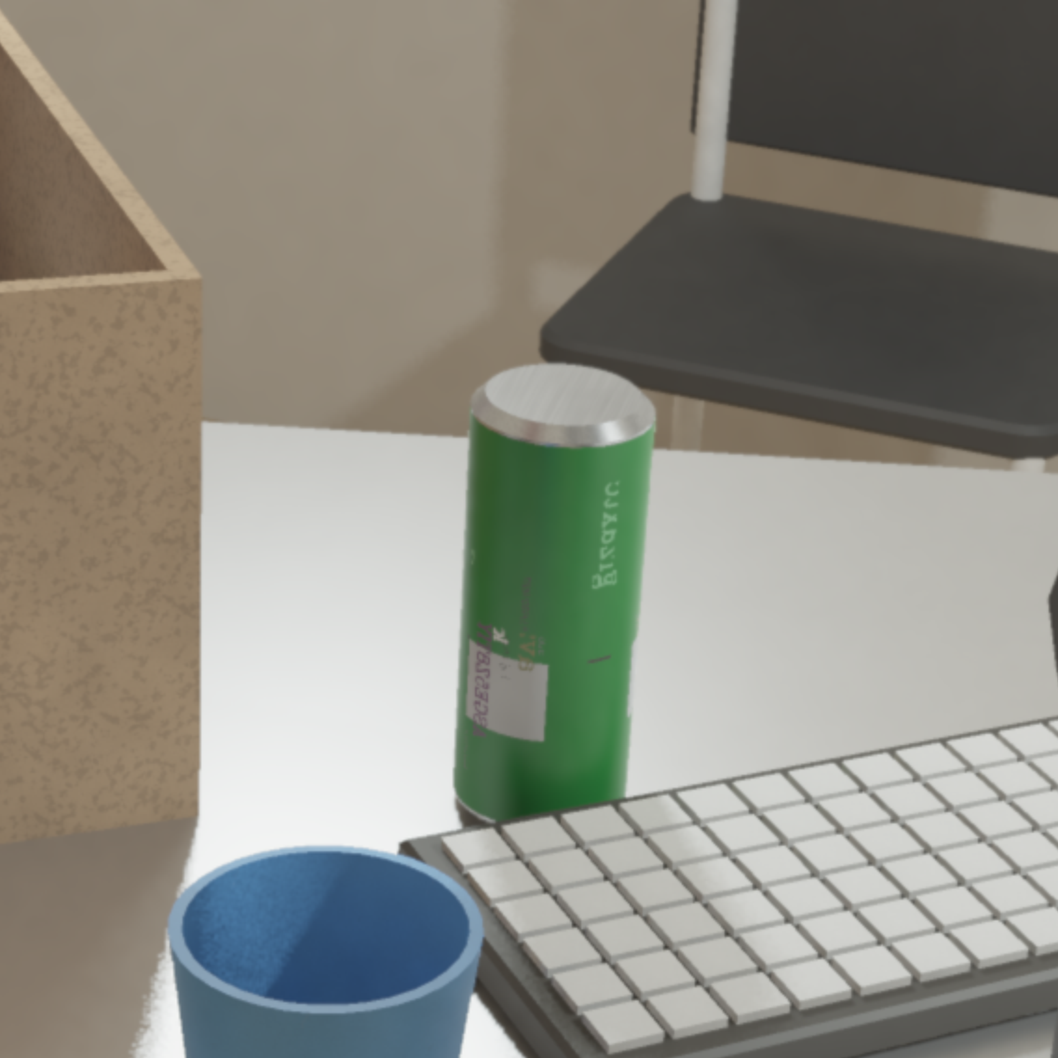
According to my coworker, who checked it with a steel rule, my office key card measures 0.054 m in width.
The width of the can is 0.051 m.
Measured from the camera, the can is 0.883 m away.
